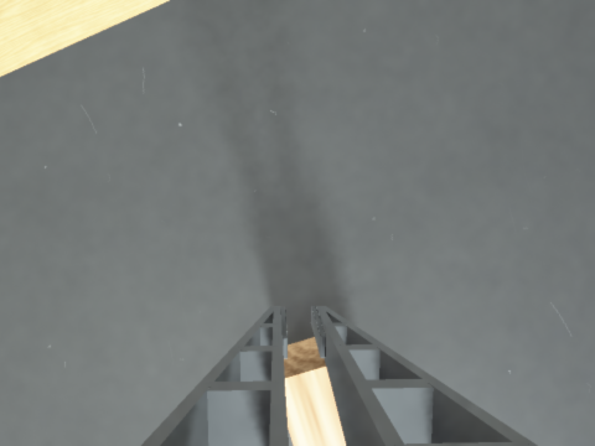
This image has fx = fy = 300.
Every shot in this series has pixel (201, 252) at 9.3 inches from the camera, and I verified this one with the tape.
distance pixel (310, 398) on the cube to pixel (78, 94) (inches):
11.5
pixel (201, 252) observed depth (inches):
9.3
